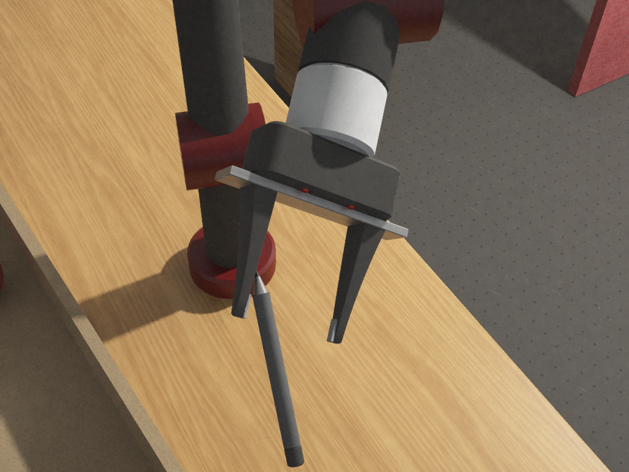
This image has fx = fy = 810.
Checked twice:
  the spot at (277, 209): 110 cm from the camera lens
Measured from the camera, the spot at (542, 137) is 217.9 cm away.
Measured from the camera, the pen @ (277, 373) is 51.1 cm away.
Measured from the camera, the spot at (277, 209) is 110 cm away.
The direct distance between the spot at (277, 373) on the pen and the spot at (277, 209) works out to 60.2 cm.
